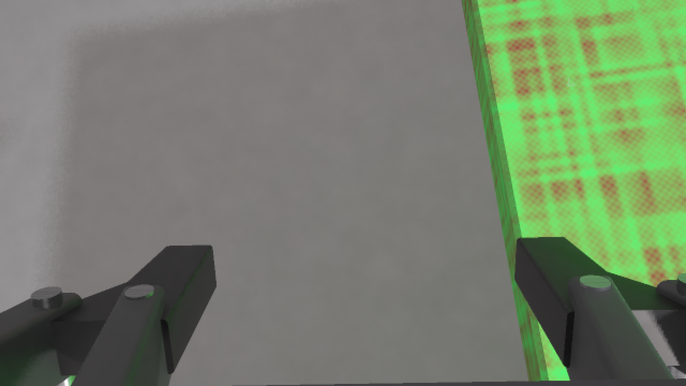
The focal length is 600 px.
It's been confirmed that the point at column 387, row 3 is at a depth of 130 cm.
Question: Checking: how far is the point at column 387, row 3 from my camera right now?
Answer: 130 cm.

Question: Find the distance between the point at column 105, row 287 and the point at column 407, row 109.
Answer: Roughly 69.2 cm.

